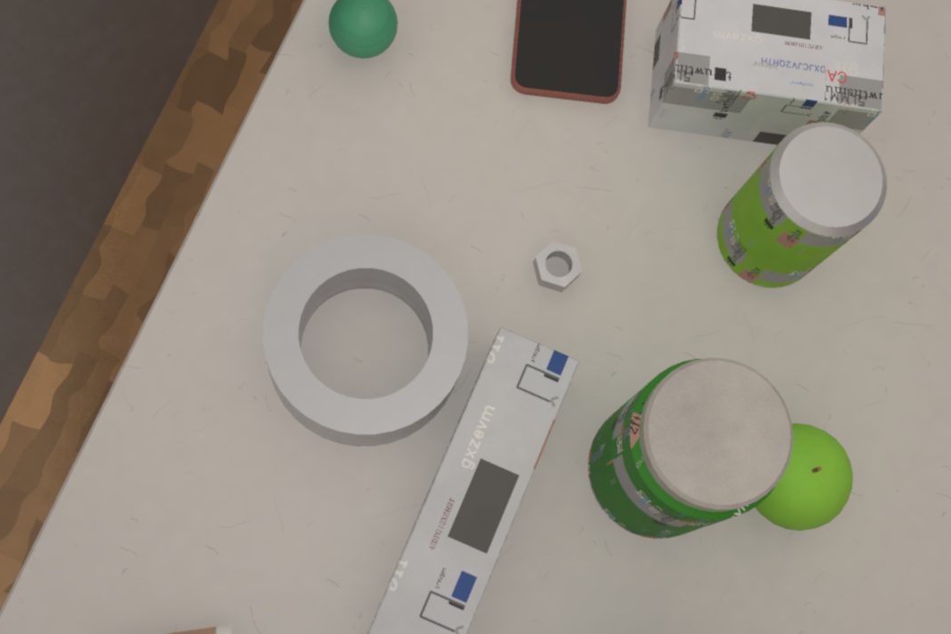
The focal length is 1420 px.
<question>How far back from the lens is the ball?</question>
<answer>about 856 mm</answer>
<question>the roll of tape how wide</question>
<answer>about 115 mm</answer>
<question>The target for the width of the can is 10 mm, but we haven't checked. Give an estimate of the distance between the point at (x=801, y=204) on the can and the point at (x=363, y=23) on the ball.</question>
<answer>about 285 mm</answer>
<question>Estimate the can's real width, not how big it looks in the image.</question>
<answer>about 62 mm</answer>
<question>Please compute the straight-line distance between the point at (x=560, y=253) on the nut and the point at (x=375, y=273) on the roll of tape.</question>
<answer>about 119 mm</answer>
